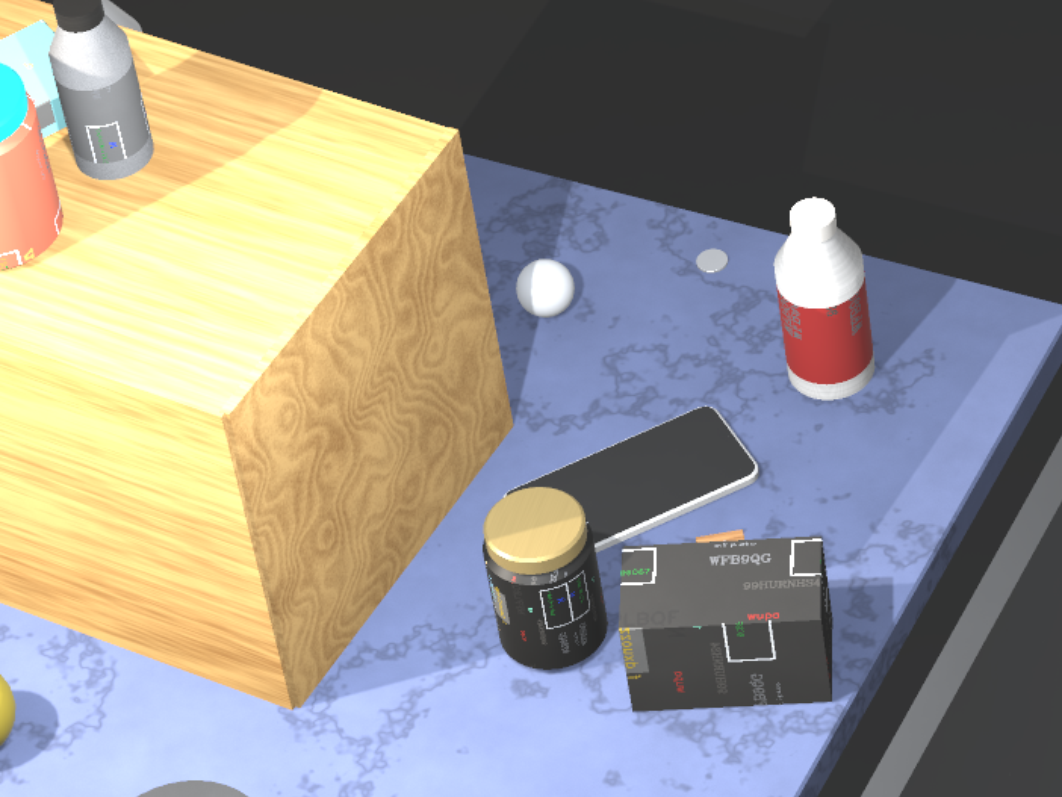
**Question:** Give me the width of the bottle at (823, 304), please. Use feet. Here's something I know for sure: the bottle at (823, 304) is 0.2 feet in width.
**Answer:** 0.2 feet.

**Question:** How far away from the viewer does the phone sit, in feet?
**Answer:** 12.2 feet.

